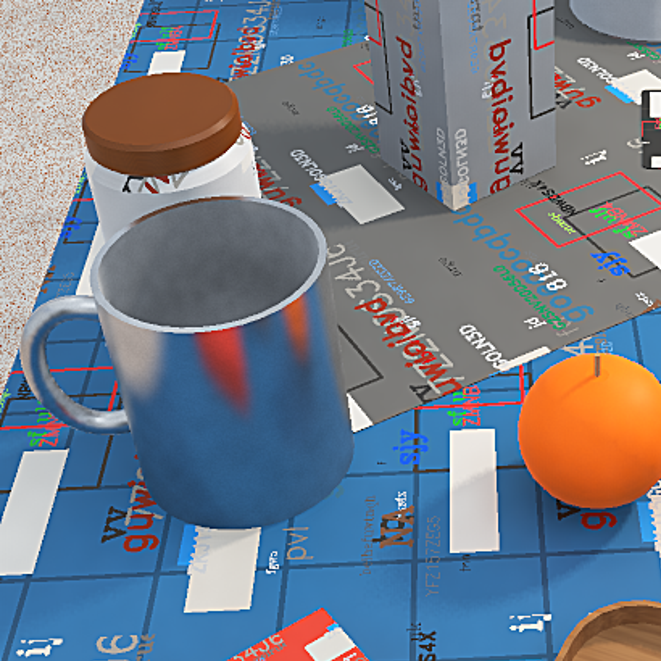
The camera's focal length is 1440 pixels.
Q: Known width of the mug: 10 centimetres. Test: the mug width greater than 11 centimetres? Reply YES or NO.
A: NO
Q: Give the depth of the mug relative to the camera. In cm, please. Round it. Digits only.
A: 43
